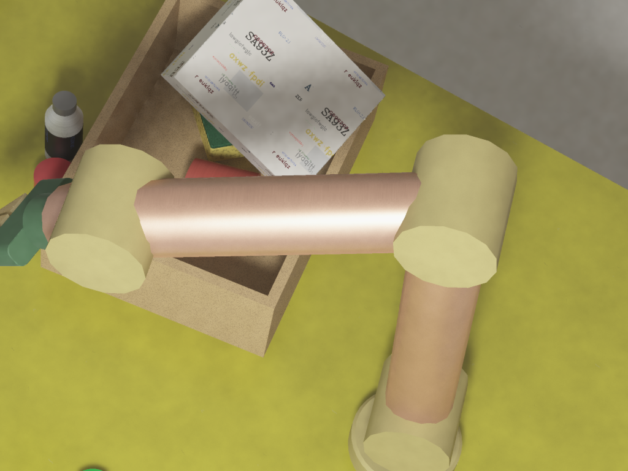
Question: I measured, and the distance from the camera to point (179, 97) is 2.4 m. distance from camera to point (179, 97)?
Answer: 2.4 m

